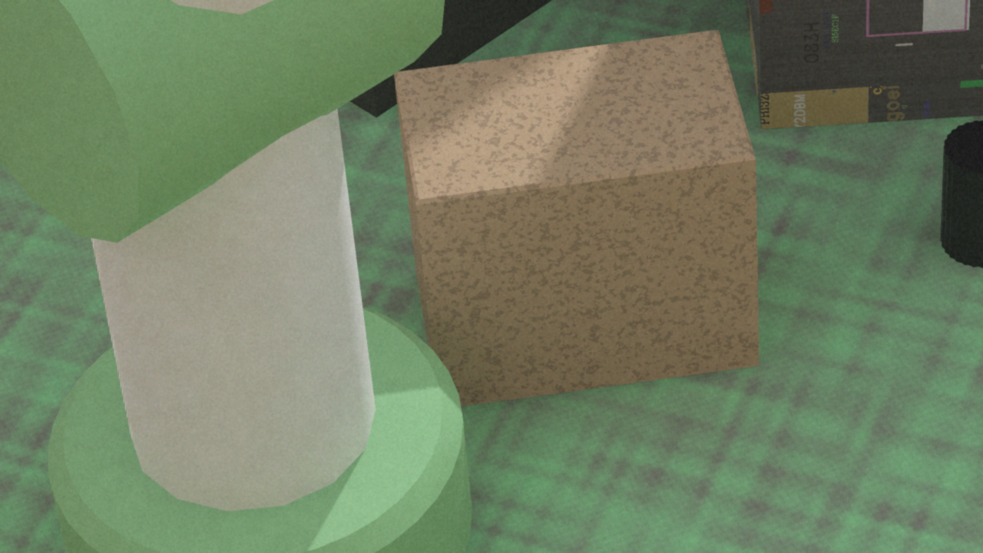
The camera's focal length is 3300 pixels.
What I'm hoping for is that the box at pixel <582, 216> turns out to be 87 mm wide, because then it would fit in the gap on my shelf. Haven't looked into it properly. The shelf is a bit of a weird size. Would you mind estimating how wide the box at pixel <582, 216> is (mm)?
The box at pixel <582, 216> has a width of 74 mm.
